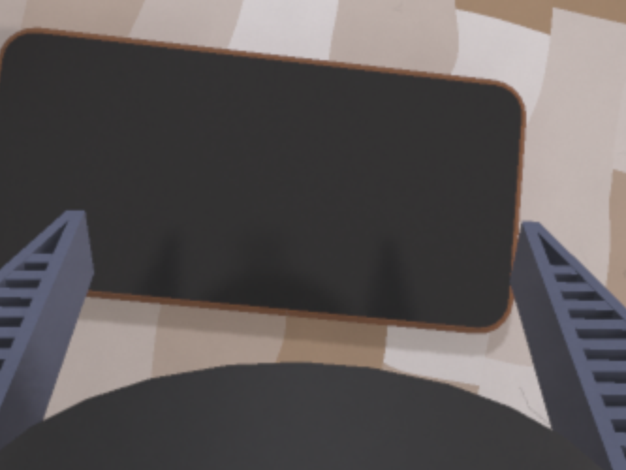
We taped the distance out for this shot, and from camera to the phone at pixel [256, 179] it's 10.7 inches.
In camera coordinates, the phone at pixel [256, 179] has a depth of 10.7 inches.
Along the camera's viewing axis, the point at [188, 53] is 10.7 inches out.
